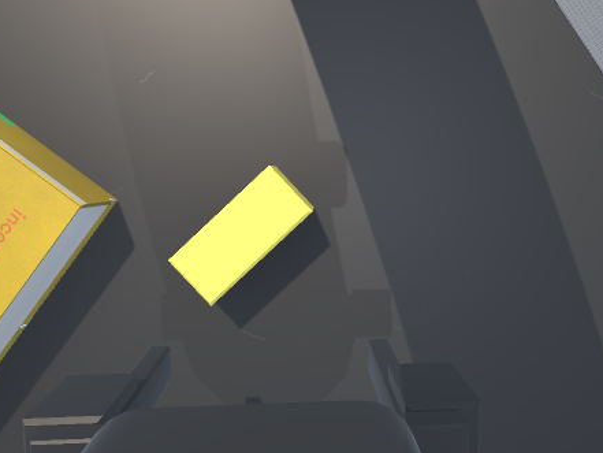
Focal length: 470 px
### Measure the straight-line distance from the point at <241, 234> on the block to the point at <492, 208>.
Straight line: 0.113 metres.

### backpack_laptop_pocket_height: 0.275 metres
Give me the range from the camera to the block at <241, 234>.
It's 0.186 metres away.

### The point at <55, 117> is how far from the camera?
Around 0.212 metres.

